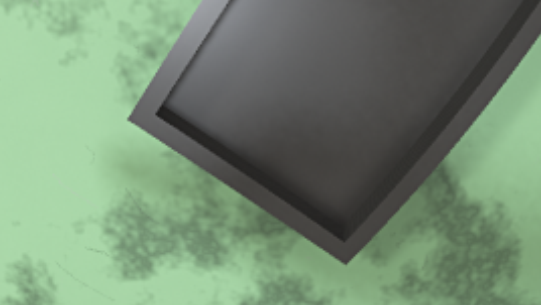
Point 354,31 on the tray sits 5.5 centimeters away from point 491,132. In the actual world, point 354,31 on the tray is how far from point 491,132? 5.5 centimeters
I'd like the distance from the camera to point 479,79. 14.2 centimeters
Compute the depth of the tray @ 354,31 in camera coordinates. 14.5 centimeters
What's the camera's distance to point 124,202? 16.9 centimeters
